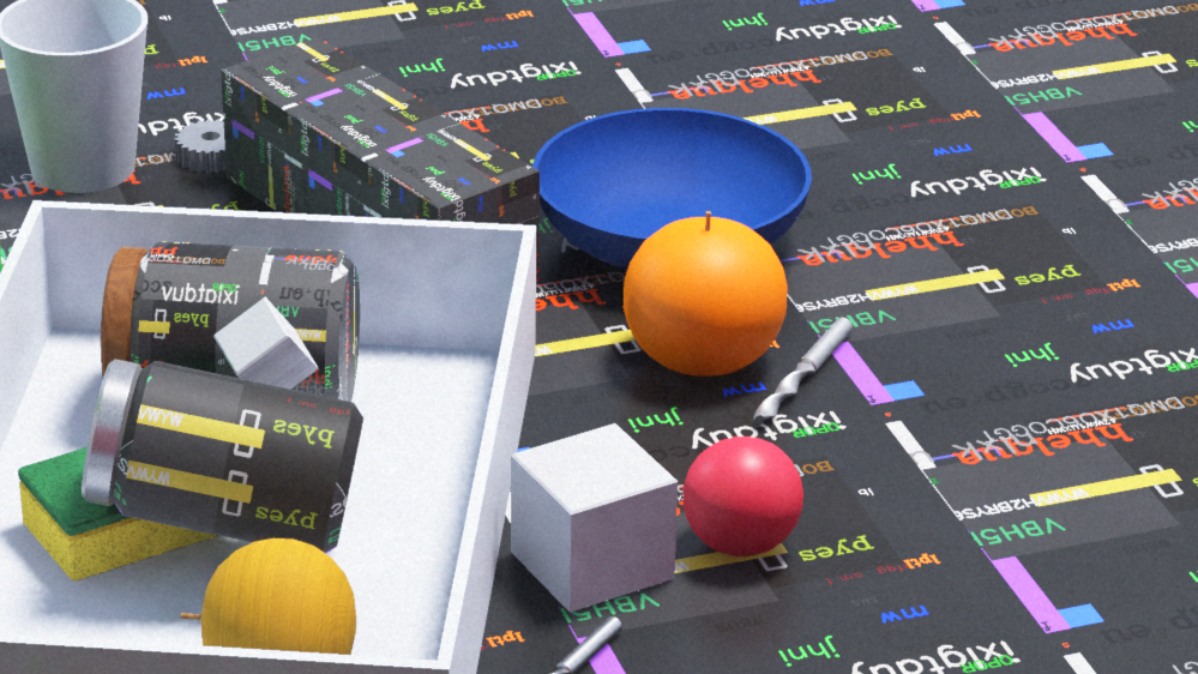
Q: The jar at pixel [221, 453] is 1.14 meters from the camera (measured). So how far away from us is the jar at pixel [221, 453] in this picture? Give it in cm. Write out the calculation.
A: Depth = 114.0 cm (from the question)
Answer: 114.0 cm
